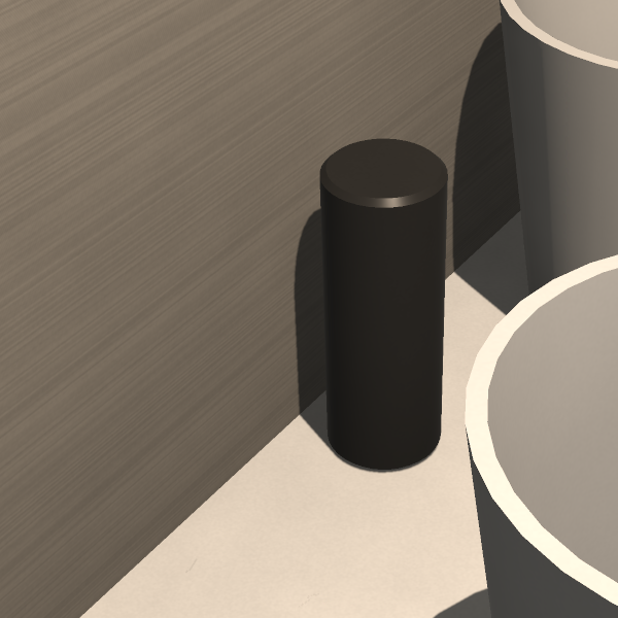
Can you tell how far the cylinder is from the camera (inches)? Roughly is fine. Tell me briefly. Close to 12 inches.
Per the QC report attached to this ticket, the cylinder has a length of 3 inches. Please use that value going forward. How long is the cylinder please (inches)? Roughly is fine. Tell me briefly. 3 inches.
